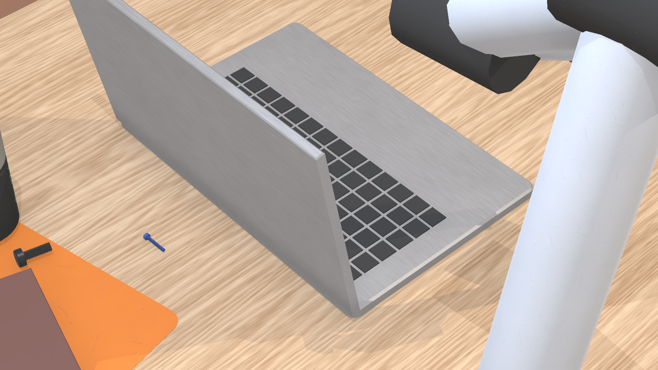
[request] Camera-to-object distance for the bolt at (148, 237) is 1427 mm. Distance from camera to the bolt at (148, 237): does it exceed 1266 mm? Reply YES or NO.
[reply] YES
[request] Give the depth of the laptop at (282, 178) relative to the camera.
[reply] about 1244 mm
